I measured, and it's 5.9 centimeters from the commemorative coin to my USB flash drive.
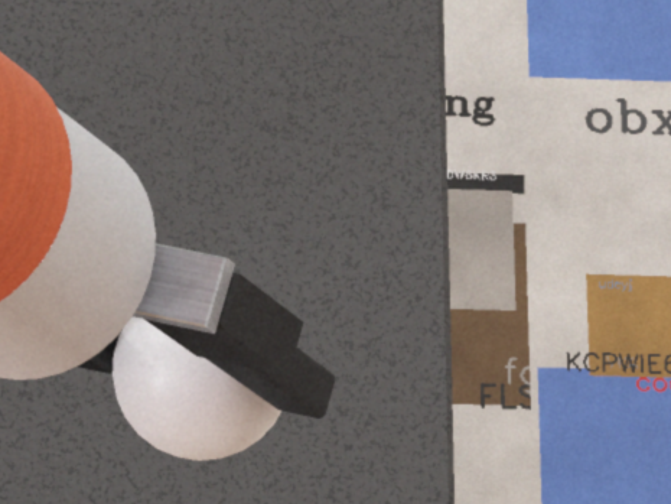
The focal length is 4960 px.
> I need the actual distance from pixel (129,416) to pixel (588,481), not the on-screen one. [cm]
95.2
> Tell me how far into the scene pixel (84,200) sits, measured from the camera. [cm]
105.2
